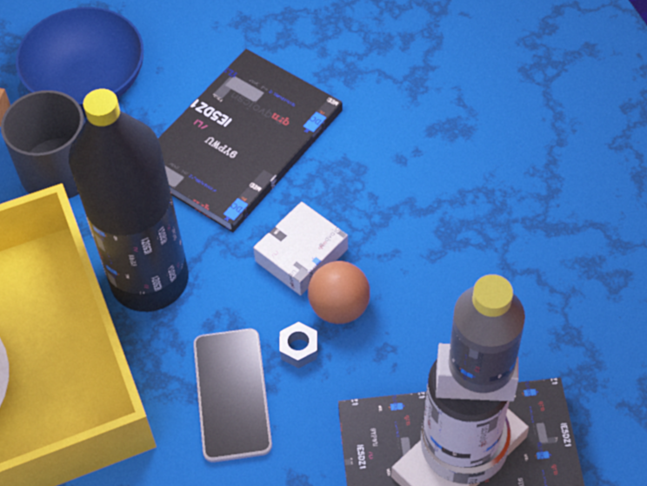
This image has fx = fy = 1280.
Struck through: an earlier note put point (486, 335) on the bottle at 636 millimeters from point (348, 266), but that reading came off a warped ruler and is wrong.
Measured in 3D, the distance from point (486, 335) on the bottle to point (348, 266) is 378 millimeters.
